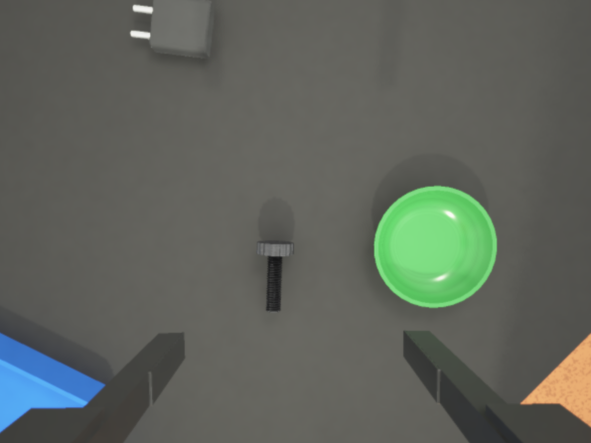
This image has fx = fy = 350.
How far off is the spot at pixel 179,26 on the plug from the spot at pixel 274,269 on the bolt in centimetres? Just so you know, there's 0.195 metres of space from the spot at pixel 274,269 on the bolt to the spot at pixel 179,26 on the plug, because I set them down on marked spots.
19.5 cm

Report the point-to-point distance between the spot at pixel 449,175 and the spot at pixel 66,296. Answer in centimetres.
32.7 cm

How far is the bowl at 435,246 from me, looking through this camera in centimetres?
27.7 cm

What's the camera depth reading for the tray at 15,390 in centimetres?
28.4 cm

